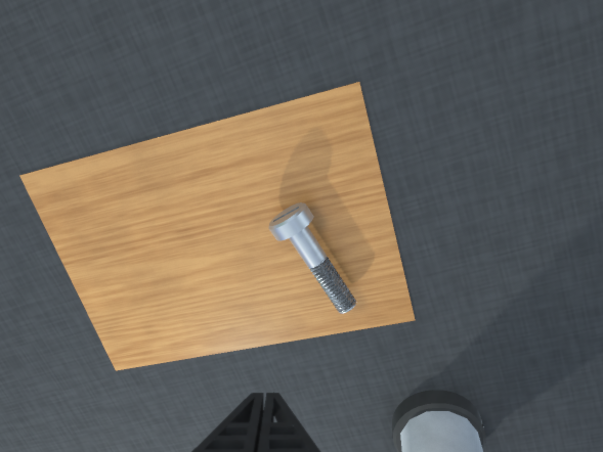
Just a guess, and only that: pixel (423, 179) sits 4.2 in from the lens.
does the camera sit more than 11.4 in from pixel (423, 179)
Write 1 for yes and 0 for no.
1

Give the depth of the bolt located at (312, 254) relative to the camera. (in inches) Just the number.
17

